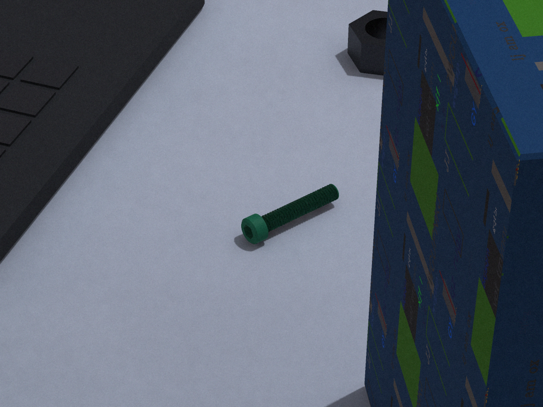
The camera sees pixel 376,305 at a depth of 398 mm.
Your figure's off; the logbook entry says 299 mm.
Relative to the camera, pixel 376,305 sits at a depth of 299 mm.
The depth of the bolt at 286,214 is 363 mm.
